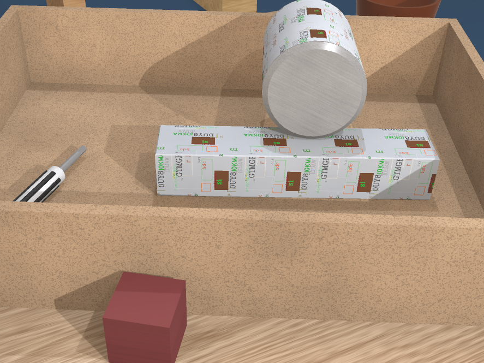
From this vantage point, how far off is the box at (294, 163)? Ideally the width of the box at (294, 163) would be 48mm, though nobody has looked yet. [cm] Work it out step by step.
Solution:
Actual size ≈ 4.4 cm
Edge pixels: (296, 197), (297, 137)
Size in pixels = √((297 - 296)² + (197 - 137)²) = 60 px
Focal length ≈ 660 px
Depth = focal length · actual size / size in pixels = 660 · 4.4 / 60 = 48.4 cm
